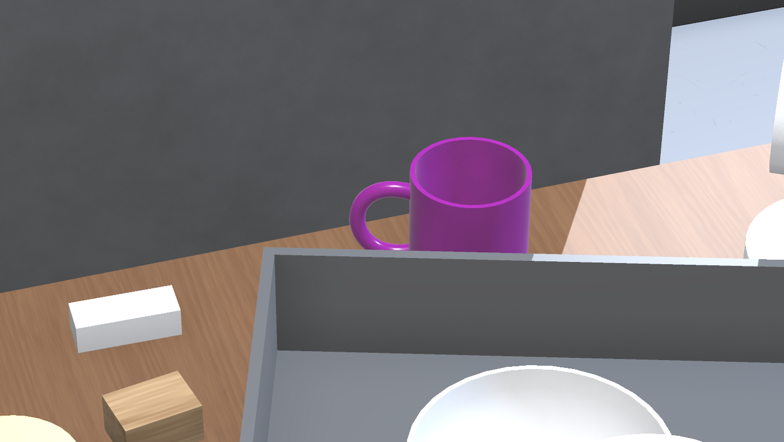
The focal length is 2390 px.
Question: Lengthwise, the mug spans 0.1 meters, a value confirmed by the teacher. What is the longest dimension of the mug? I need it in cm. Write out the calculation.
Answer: Actual span = 10.0 cm, as given
So the length is 10.0 cm.
